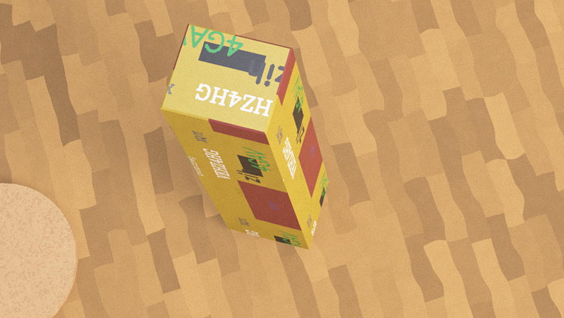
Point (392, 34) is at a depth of 79 cm.
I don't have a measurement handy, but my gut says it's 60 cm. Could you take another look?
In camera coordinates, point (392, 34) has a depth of 79 cm.
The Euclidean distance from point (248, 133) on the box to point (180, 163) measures 20 cm.
